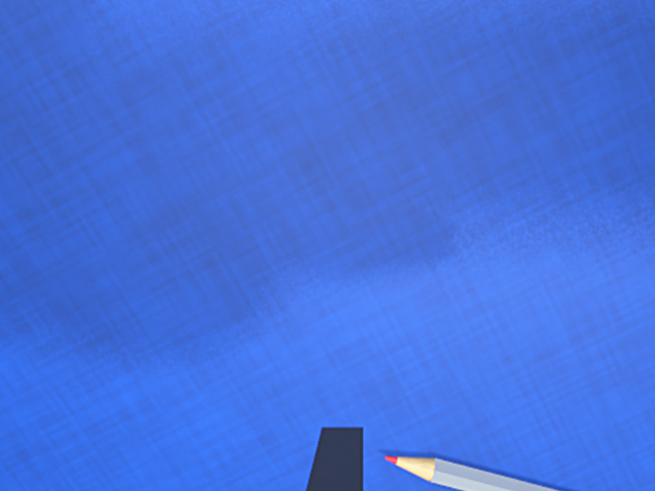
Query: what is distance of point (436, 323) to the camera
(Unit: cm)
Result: Close to 22.1 cm.
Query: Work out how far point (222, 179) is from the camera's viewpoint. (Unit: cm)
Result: Looks like 21 cm.
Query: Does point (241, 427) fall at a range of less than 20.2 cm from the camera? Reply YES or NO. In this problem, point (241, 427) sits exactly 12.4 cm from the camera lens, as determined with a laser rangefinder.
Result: YES
